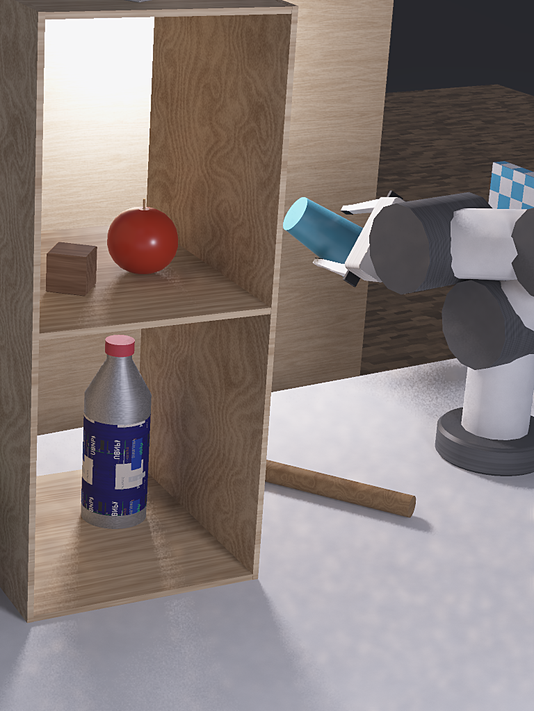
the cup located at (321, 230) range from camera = 2.21 m
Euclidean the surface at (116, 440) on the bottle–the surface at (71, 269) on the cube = 0.23 m
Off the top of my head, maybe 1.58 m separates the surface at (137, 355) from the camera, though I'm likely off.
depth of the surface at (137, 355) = 2.42 m
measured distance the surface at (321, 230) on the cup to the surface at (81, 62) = 0.38 m
